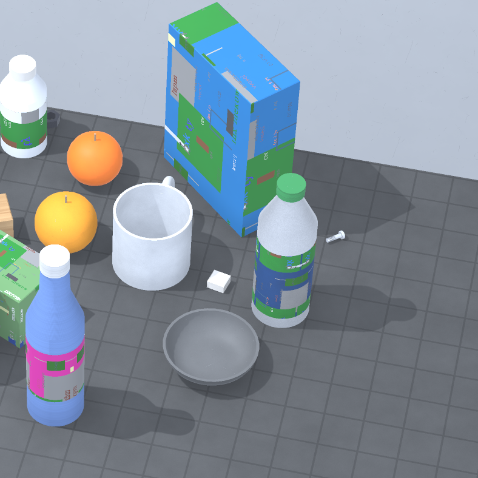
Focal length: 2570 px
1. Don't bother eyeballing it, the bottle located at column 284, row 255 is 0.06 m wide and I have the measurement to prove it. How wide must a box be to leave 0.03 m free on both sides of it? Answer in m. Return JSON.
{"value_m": 0.12}
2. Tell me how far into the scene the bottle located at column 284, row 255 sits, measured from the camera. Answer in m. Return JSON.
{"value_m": 2.65}
